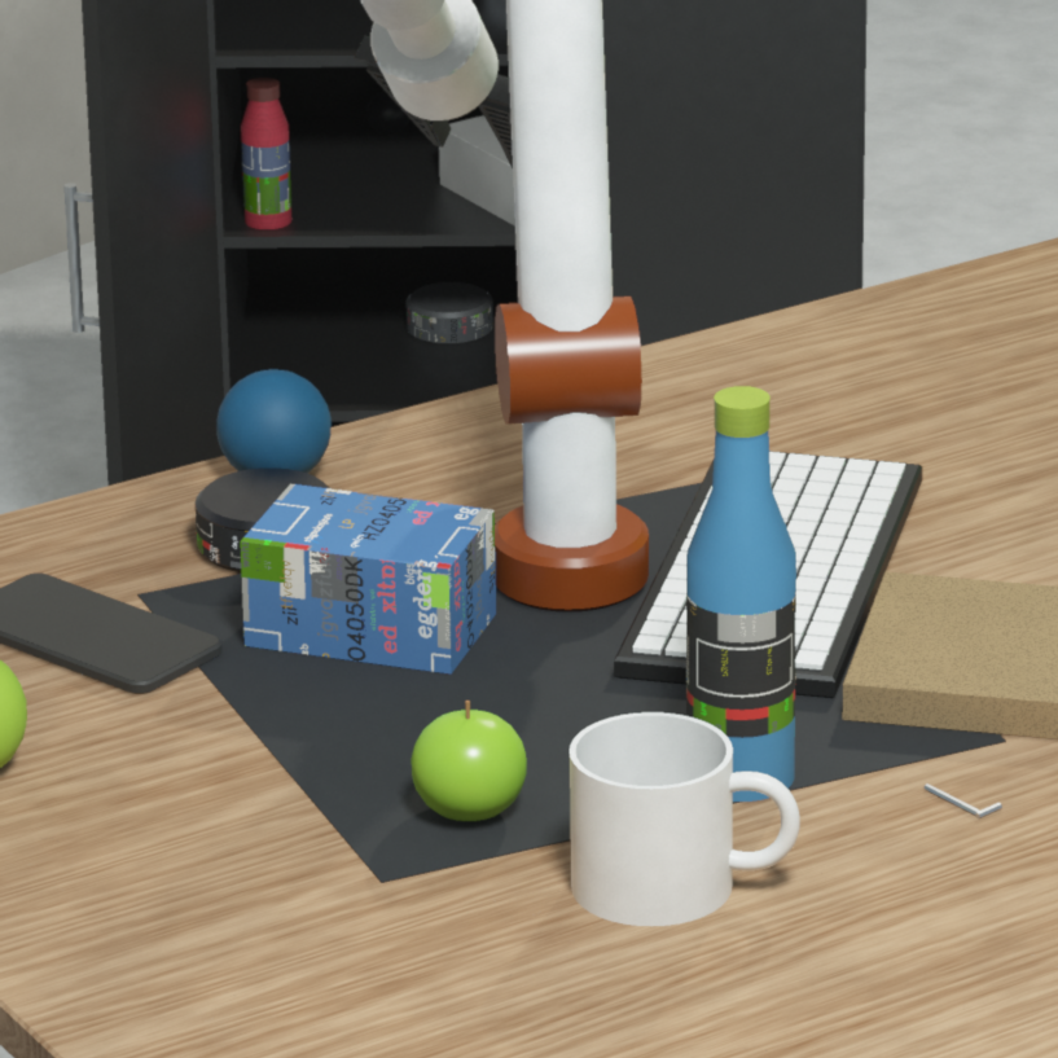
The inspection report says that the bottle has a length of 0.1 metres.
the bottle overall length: 0.1 metres
